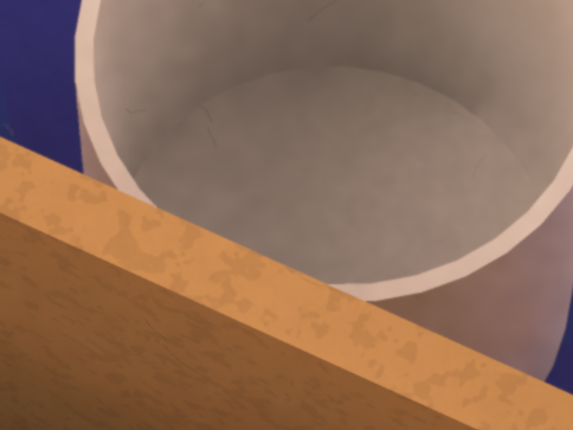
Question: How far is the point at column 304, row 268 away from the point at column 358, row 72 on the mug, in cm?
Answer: 4

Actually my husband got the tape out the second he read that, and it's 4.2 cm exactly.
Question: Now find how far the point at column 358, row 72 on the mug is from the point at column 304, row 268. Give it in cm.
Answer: 4.2

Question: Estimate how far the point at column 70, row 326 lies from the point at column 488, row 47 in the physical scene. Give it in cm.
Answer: 21.4

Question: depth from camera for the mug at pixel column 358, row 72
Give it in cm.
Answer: 82.7

